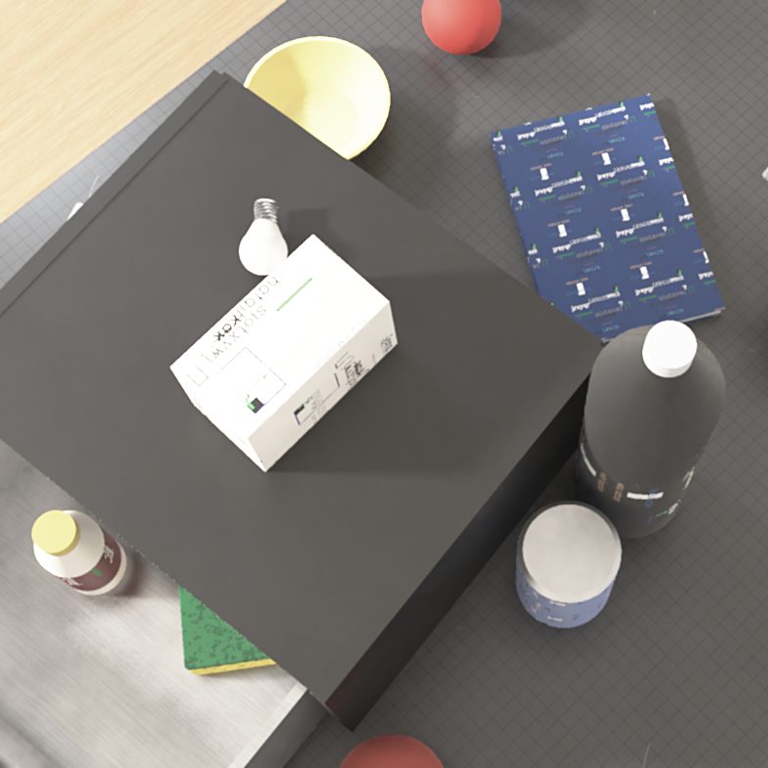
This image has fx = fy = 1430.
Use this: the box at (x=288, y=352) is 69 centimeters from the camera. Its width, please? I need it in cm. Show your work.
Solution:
Depth ≈ 69.0 cm (from the question)
Edge pixels: (215, 422), (362, 278)
Size in the image = √((362 - 215)² + (422 - 278)²) = 206 px
Actual size = depth · size in the image / focal length = 69.0 · 206 / 1430 = 9.9 cm
